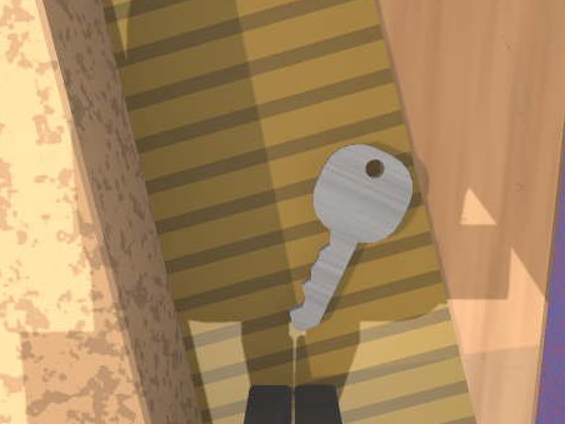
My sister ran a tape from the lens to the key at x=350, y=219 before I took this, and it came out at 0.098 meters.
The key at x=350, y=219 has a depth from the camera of 0.098 meters.
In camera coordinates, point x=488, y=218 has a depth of 0.102 meters.
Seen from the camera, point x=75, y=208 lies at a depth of 0.074 meters.
